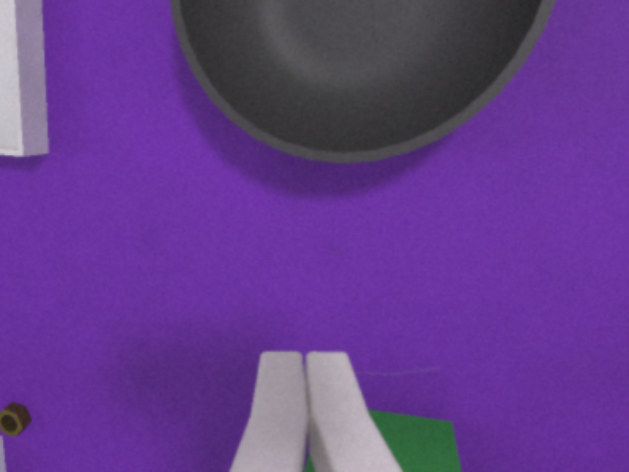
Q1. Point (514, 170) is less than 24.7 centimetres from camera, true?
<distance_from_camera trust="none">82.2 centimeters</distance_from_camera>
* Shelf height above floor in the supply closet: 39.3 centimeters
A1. Yes

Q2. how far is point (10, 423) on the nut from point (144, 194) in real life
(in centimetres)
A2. 13.4

